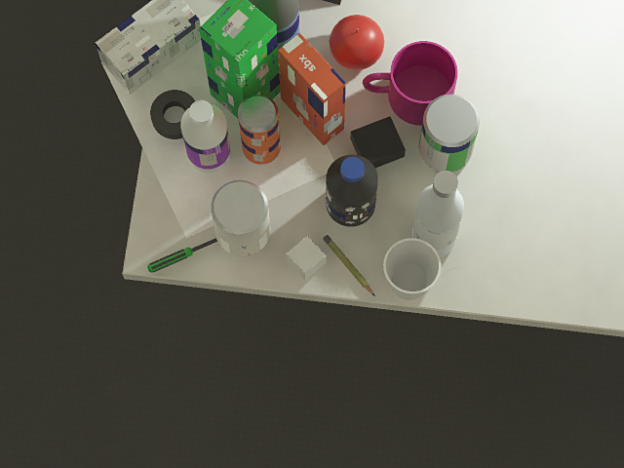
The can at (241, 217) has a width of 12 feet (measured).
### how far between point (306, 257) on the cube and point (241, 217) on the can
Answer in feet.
0.4 feet.

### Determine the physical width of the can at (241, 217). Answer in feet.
Roughly 0.2 feet. The 12 feet figure must have the wrong number or unit.

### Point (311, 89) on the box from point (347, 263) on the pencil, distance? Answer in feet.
0.8 feet.

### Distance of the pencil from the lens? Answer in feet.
7.4 feet.

